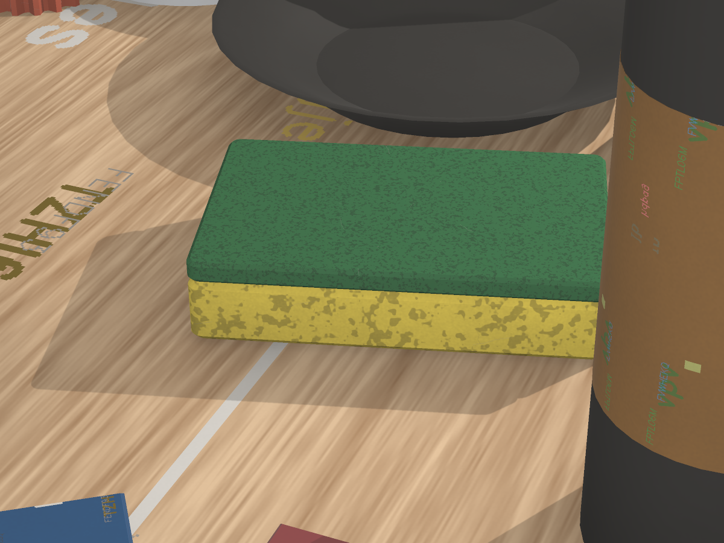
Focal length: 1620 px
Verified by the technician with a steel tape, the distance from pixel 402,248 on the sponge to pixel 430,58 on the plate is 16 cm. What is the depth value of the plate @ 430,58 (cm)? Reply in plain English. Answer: Measured from the camera, the plate @ 430,58 is 55.4 cm away.
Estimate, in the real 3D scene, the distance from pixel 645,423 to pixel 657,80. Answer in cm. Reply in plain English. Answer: The straight-line distance between pixel 645,423 and pixel 657,80 is 7.1 cm.
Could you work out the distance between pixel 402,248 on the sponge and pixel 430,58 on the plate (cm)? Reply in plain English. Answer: In the real scene, pixel 402,248 on the sponge and pixel 430,58 on the plate are separated by 16 cm, point to point.
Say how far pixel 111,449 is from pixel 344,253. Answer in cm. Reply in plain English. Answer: The 3D distance between pixel 111,449 and pixel 344,253 comes to 7.7 cm.
